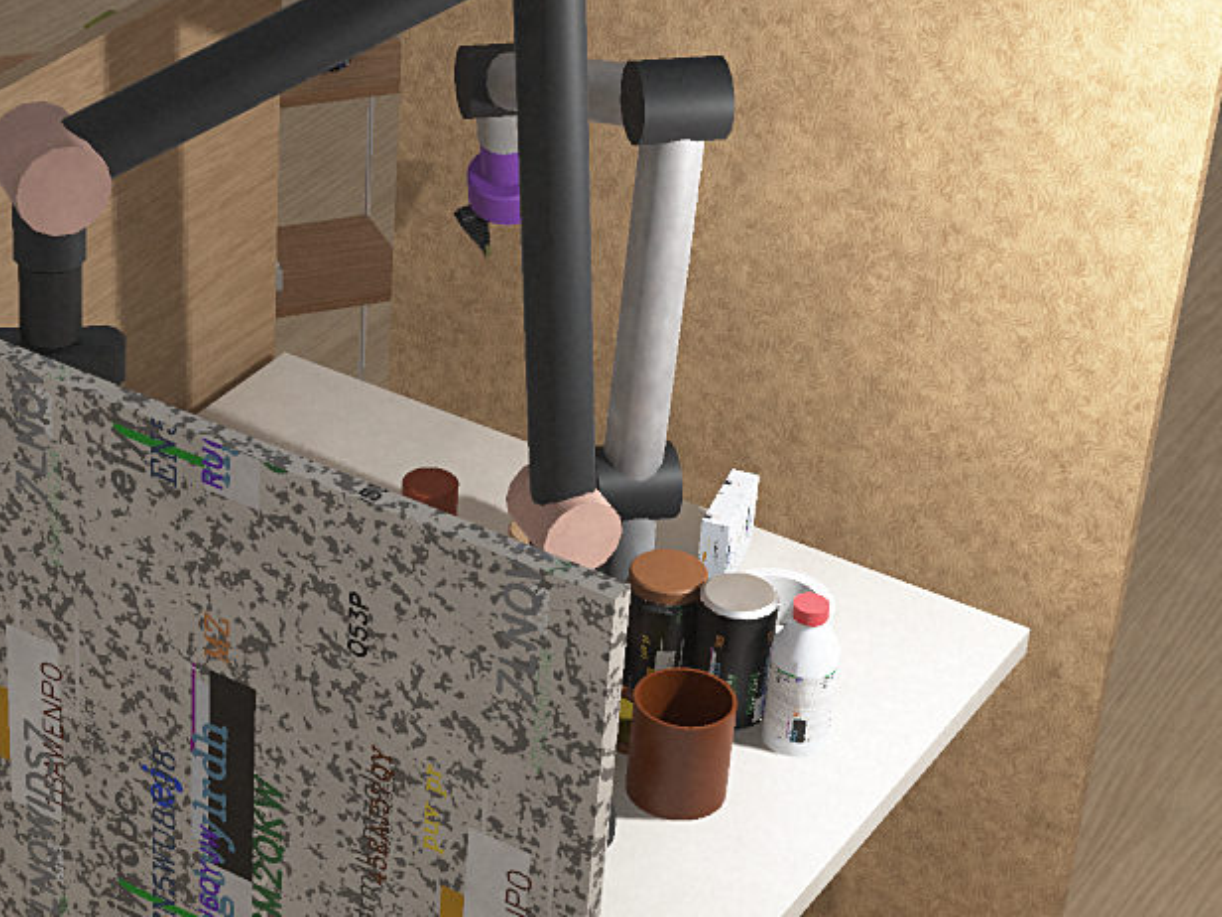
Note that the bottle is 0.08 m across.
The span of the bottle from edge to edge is 0.08 m.
